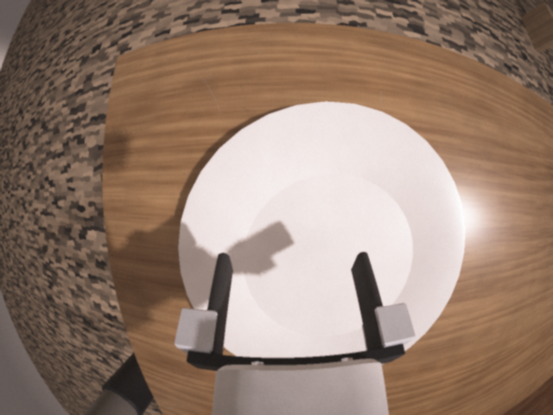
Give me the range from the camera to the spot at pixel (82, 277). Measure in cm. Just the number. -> 106.5
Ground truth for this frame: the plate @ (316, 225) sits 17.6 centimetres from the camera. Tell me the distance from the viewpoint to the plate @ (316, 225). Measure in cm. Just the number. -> 17.6
